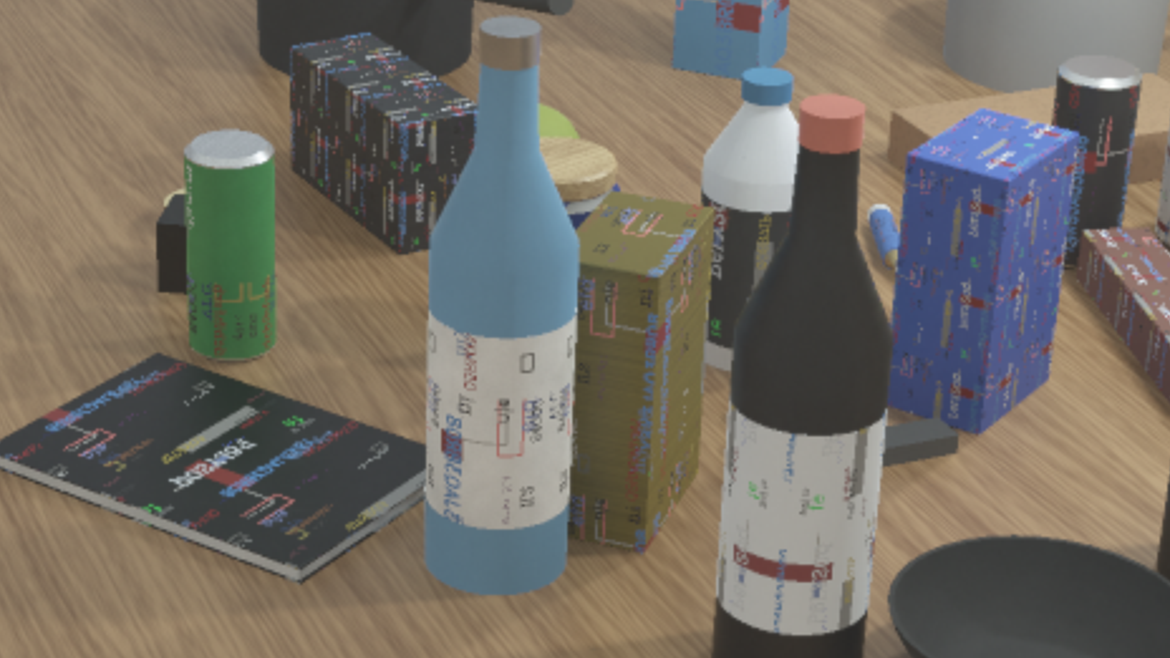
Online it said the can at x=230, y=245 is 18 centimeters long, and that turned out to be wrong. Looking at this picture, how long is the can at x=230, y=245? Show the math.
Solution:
Depth ≈ 171.9 cm
Endpoints: (228, 132), (232, 361)
Span in the image = √((232 - 228)² + (361 - 132)²) = 229 px
Focal length ≈ 2880 px
Actual span = depth × span in the image / focal length = 171.9 × 229 / 2880 = 13.7 cm
